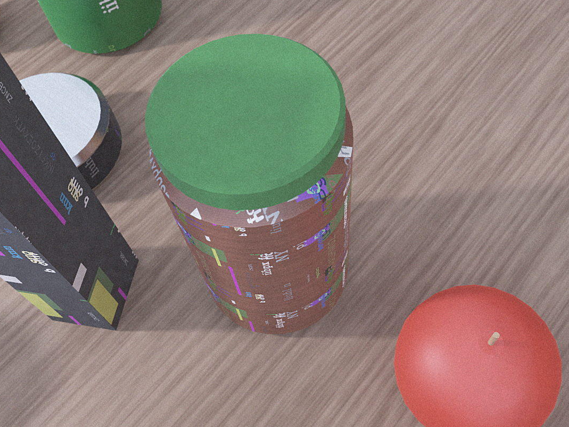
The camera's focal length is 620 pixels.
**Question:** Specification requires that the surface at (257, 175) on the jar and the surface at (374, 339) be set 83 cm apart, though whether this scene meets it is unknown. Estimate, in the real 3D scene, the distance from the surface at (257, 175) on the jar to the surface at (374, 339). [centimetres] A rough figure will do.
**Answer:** 16 cm.

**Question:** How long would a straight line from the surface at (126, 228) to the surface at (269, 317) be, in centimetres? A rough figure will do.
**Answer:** 12 cm.

